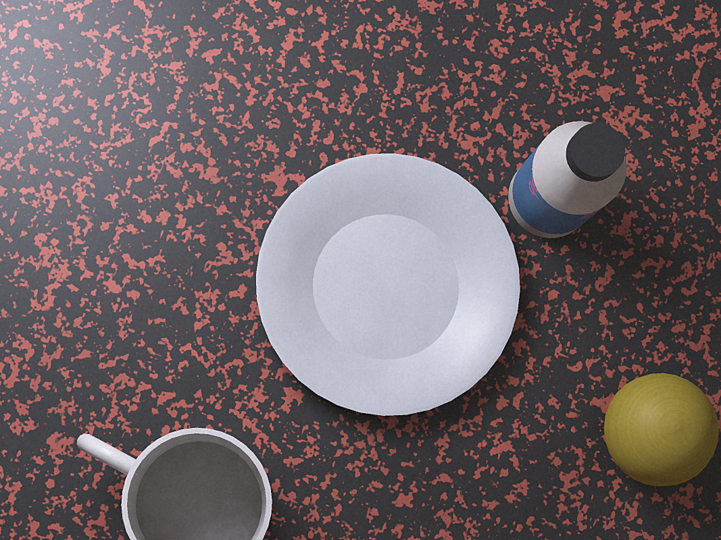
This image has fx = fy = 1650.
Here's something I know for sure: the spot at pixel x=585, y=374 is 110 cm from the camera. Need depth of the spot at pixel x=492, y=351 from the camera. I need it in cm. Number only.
107.7

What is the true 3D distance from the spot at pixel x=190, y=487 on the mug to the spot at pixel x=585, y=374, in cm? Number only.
27.1

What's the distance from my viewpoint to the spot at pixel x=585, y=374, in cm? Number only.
110

